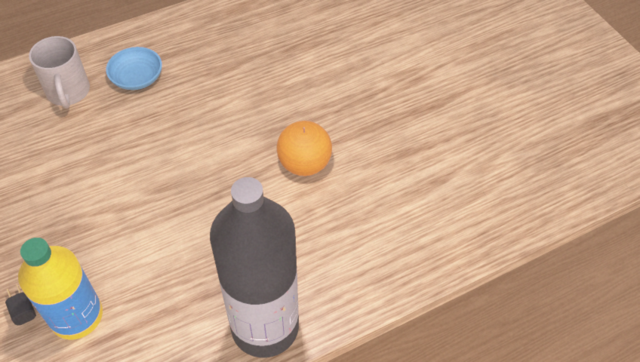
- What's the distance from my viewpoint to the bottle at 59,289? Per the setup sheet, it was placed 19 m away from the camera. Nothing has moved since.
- I think there's been a mix-up: it looks like 0.826 m, not 19 m.
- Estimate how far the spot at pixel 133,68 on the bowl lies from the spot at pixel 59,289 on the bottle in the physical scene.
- 0.474 m.
